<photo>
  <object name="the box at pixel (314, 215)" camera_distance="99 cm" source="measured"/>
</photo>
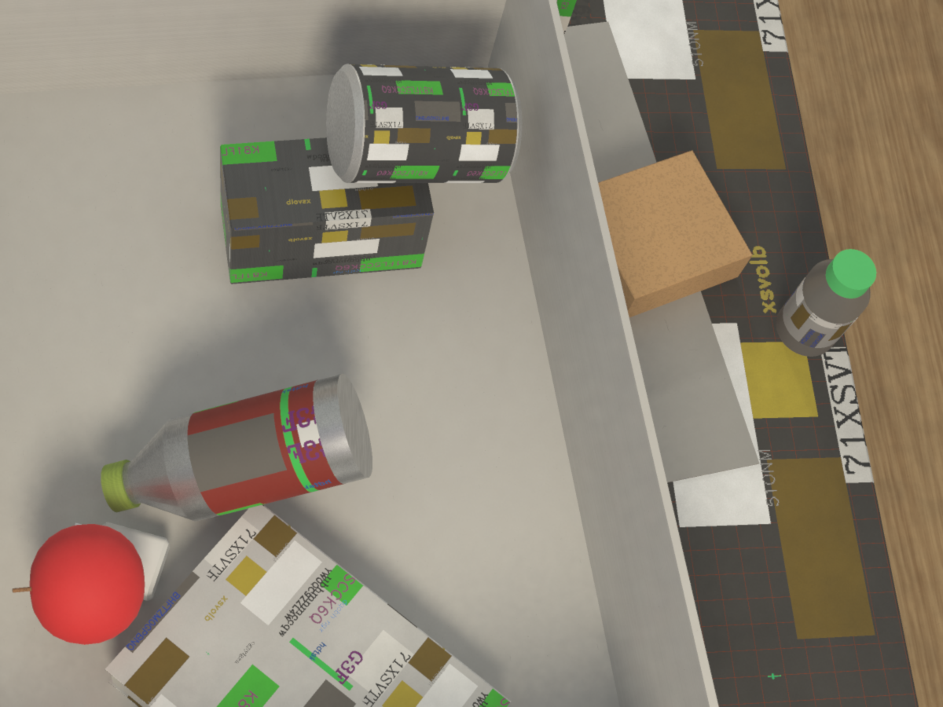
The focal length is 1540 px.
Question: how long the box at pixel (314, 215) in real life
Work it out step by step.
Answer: Distance ≈ 99.0 cm (given)
Endpoints: (222, 214), (431, 197)
Size in pixels = √((431 - 222)² + (214 - 197)²) = 210 px
Physical size = distance · size in pixels / focal length = 99.0 · 210 / 1540 = 13.5 cm
